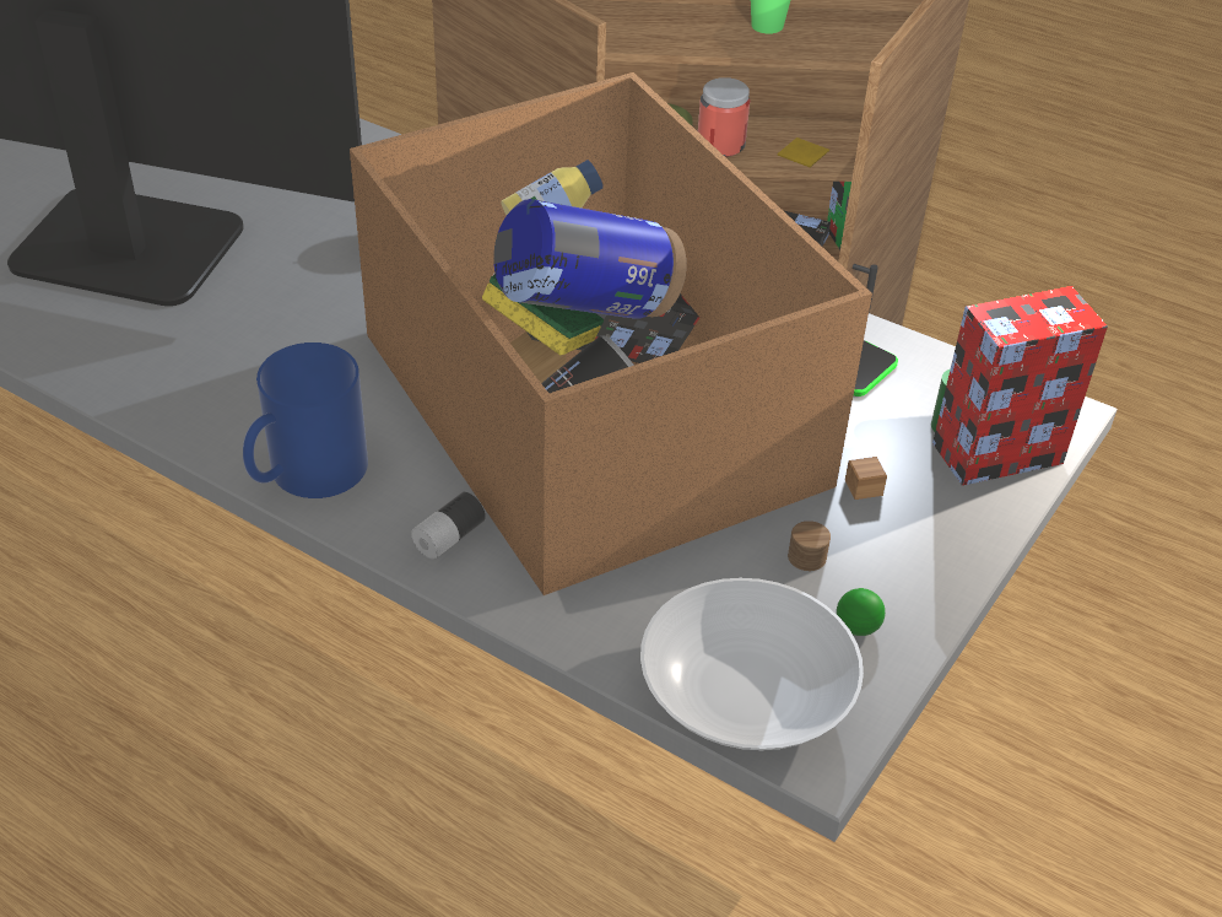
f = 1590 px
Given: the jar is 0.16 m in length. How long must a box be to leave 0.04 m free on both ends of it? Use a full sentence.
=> Going by the figure you gave, it's 0.24 m.
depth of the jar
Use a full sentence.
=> The depth of the jar is 1.26 m.
